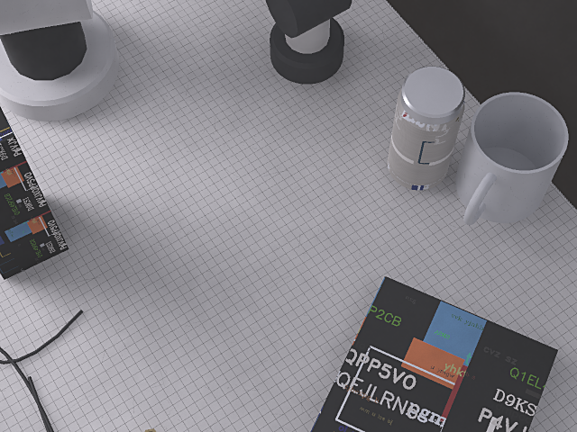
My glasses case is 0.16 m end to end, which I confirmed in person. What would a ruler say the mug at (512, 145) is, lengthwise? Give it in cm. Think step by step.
Depth ≈ 91.3 cm
Edges: (492, 221), (530, 95)
Span in pixels = √((530 − 492)² + (221 − 95)²) = 132 px
Focal length ≈ 960 px
Physical span = depth × span in pixels ÷ focal length = 91.3 × 132 ÷ 960 = 12.6 cm
